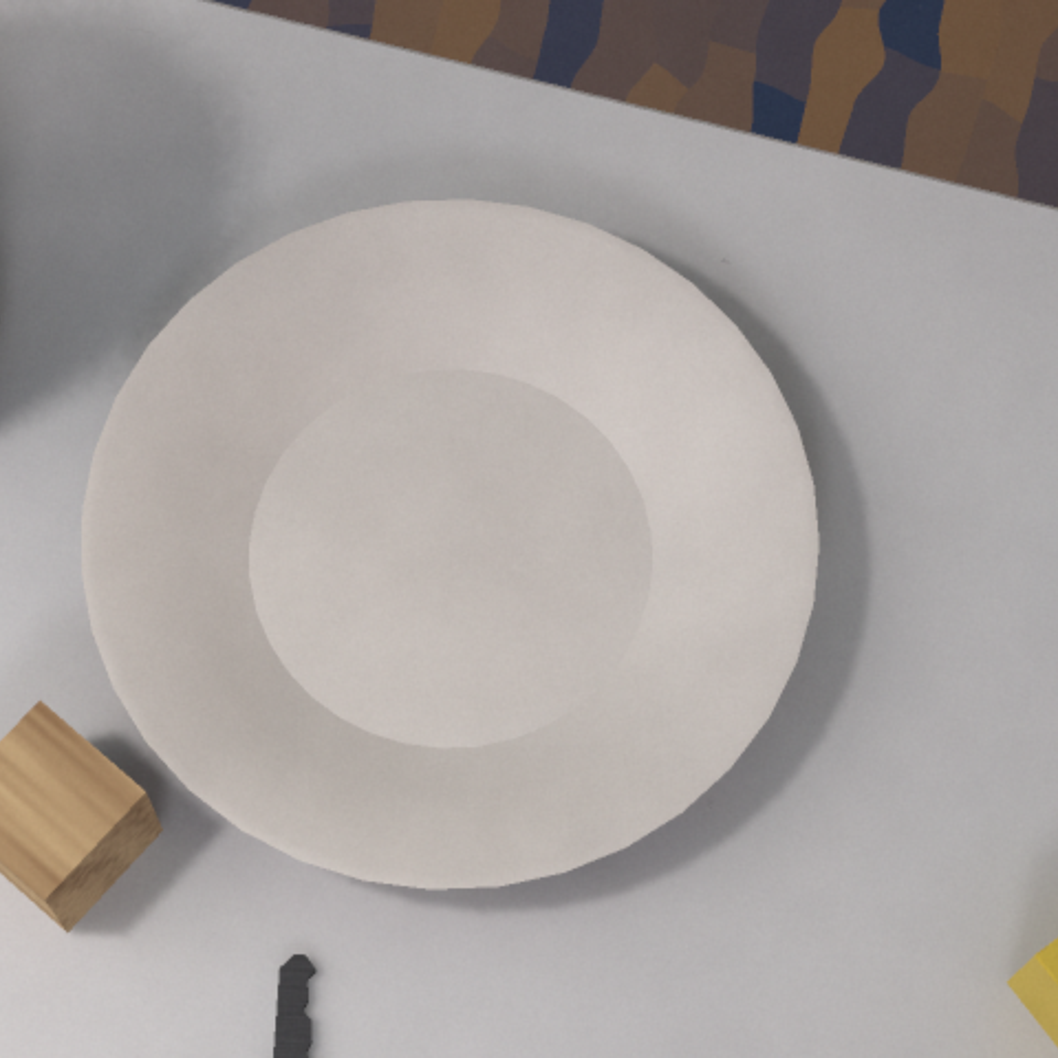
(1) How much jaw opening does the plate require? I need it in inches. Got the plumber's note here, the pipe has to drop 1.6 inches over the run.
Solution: 6.3
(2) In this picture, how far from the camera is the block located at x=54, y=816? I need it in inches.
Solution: 20.9
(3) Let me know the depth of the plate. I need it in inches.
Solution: 22.9
